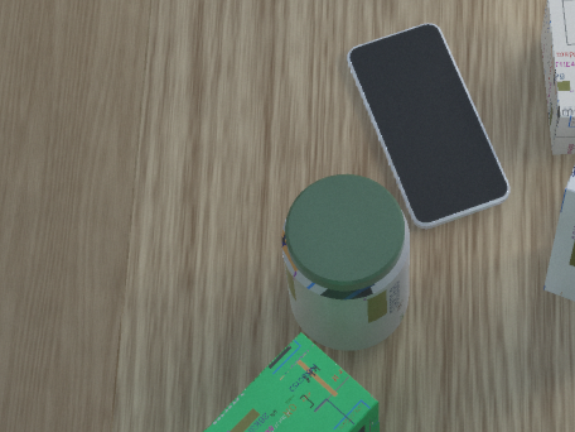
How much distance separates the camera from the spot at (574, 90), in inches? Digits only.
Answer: 49.5
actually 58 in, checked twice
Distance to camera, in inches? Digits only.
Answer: 58
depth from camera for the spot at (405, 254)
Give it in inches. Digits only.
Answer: 53.8
